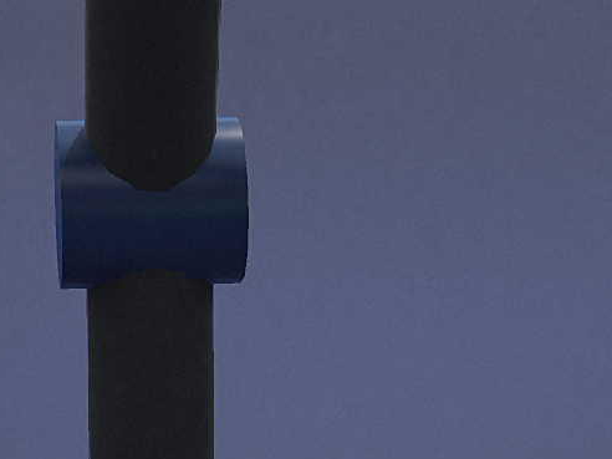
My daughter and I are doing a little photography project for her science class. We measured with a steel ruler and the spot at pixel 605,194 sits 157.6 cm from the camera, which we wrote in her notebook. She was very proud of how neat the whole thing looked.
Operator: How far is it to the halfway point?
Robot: 78.8 cm
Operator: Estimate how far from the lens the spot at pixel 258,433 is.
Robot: 109.7 cm
